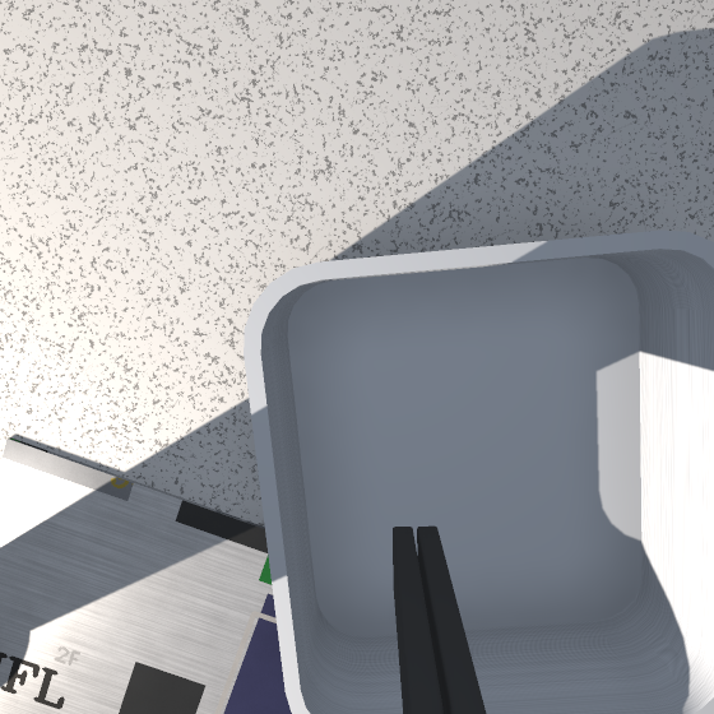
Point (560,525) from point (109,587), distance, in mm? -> 248 millimeters.
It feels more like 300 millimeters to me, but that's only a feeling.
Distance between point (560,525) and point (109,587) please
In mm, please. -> 248 millimeters.
